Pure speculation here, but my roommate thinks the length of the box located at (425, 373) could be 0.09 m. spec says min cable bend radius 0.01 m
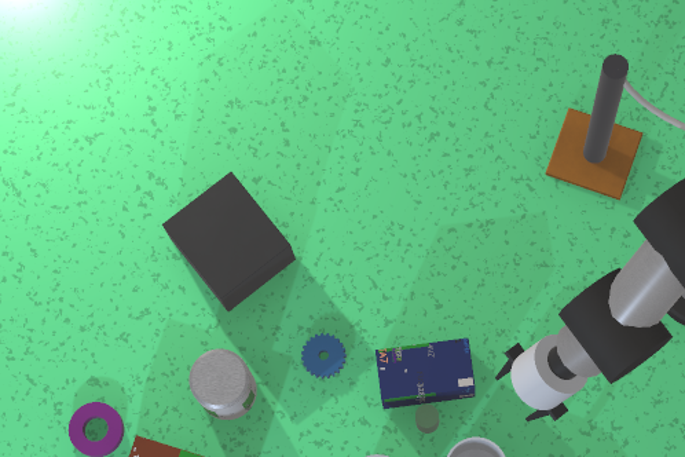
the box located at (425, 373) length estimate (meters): 0.12
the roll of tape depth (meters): 2.7
